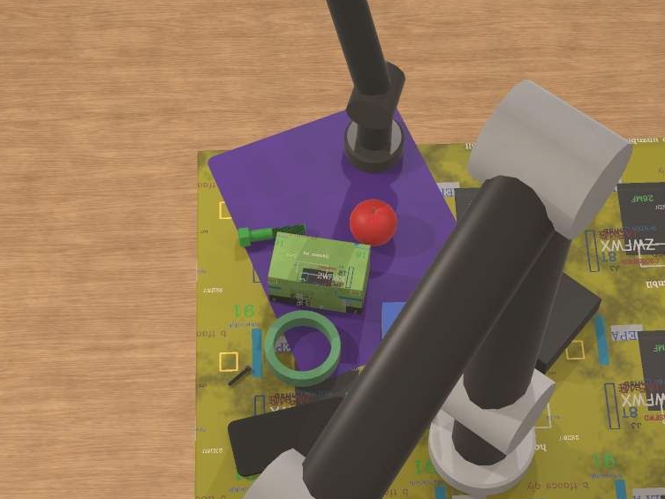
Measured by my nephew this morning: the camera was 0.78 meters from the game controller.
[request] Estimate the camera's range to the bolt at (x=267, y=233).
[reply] 2.15 meters.
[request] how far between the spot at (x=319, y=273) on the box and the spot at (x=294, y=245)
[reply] 0.05 meters.
